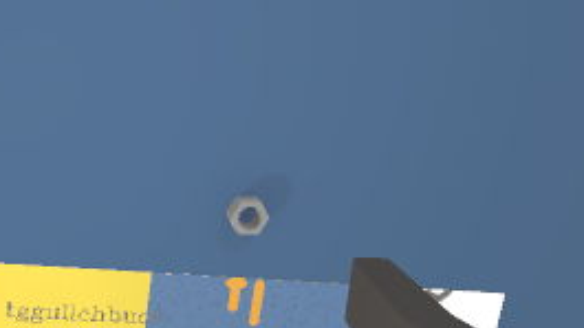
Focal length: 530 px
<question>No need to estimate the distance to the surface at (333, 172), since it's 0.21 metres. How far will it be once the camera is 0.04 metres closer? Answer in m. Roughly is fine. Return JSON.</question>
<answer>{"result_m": 0.17}</answer>
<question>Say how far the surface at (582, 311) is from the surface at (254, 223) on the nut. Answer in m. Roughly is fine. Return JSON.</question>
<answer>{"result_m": 0.15}</answer>
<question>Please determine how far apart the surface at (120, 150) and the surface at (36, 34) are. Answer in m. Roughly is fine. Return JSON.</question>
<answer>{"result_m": 0.05}</answer>
